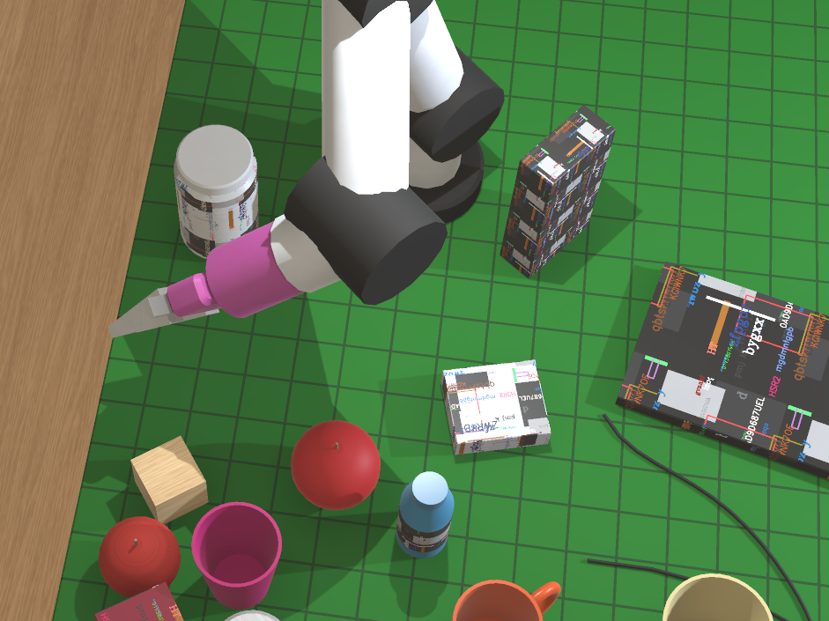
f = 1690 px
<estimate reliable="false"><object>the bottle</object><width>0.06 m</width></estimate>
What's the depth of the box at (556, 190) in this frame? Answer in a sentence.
The box at (556, 190) has a depth from the camera of 1.51 m.
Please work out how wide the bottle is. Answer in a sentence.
For the bottle, the width is 0.04 m.
